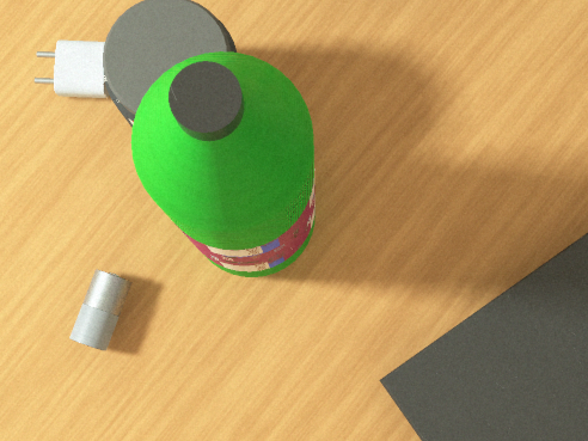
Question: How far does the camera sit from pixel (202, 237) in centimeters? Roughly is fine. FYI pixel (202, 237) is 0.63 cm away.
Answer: 0.63 cm can't be right. It looks like about 54 cm.

